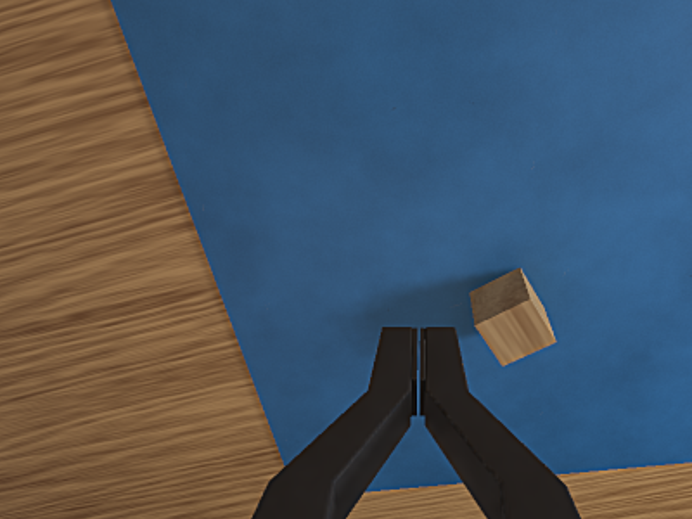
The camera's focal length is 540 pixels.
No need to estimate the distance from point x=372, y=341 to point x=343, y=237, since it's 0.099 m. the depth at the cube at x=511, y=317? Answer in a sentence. That's 0.37 m.
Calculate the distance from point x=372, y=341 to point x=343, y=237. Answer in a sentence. It comes to 0.099 m.
